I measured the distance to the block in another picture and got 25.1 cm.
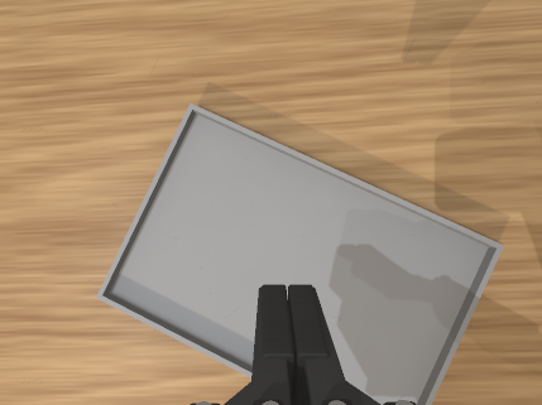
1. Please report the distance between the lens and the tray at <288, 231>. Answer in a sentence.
Along the camera's viewing axis, the tray at <288, 231> is 23.1 cm out.
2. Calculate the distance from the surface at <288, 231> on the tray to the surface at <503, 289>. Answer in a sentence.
The segment joining the surface at <288, 231> on the tray and the surface at <503, 289> has a length of 13.7 cm.
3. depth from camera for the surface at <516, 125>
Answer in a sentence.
Measured from the camera, the surface at <516, 125> is 23.3 cm away.
